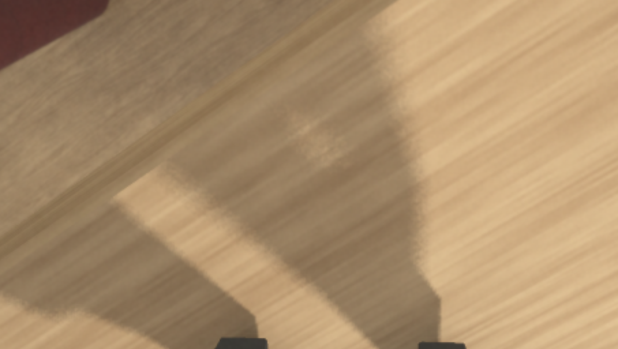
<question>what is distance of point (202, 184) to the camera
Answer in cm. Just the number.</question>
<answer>10.9</answer>
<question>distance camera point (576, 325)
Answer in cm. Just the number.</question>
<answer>11.9</answer>
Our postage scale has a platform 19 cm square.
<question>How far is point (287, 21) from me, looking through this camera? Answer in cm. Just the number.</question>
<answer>83.6</answer>
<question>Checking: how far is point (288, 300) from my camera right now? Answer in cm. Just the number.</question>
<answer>12.1</answer>
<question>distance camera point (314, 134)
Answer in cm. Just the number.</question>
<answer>10.2</answer>
